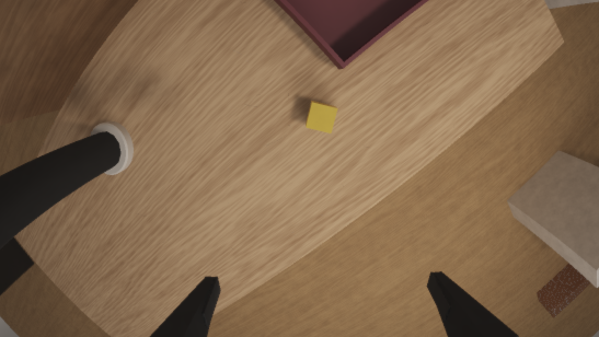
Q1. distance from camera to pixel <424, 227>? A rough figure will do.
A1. approx. 139 cm

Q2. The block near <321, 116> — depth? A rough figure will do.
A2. approx. 39 cm

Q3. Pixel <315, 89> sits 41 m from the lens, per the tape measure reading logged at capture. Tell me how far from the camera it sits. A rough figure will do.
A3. Roughly 41 cm. The 41 m figure must have the wrong number or unit.

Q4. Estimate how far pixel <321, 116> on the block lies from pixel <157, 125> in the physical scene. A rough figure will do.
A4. approx. 26 cm

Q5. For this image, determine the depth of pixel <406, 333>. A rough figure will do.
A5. approx. 164 cm

